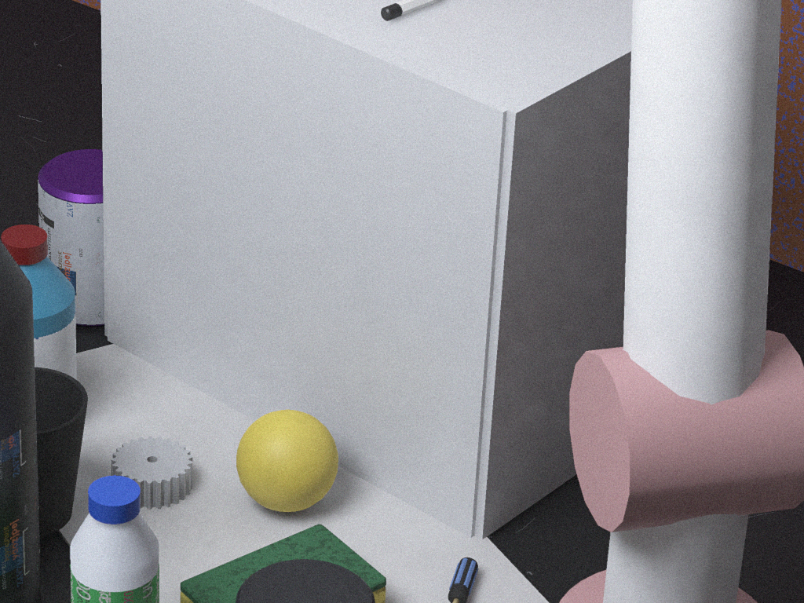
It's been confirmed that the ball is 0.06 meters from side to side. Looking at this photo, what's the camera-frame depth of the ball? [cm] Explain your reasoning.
Actual size ≈ 6.0 cm (from the question)
Edge pixels: (236, 460), (338, 460)
Size in pixels = 338 - 236 = 102 px
Focal length ≈ 2770 px
Distance = focal length · actual size / size in pixels = 2770 · 6.0 / 102 = 162.9 cm
